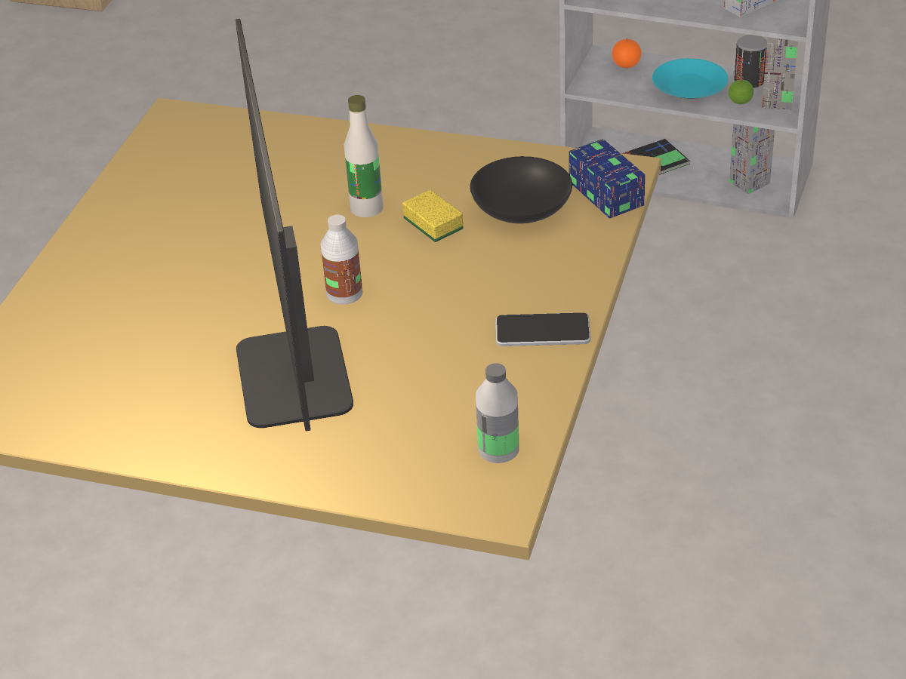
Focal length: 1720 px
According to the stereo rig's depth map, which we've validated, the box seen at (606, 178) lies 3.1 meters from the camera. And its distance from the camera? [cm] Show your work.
Depth ≈ 310.0 cm, as given
No estimate is needed, so the answer is 310.0 cm.
